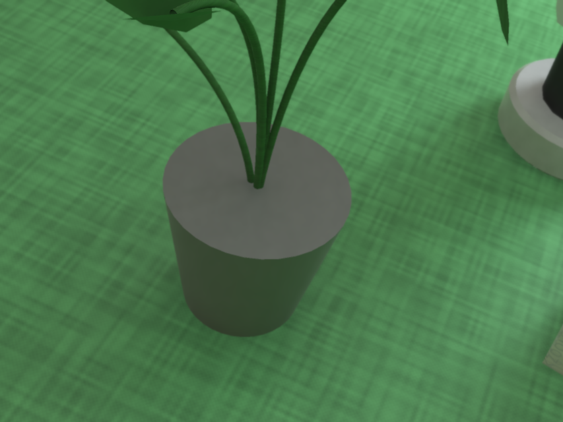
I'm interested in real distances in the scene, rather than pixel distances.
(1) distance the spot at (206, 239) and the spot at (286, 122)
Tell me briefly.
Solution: Straight line: 22.5 centimeters.
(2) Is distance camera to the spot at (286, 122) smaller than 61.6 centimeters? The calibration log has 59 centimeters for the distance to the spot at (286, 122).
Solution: Yes
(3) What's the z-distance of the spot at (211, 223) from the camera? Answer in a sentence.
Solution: It's 40.3 centimeters away.
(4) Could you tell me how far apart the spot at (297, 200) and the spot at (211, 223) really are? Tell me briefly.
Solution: Straight line: 4.7 centimeters.
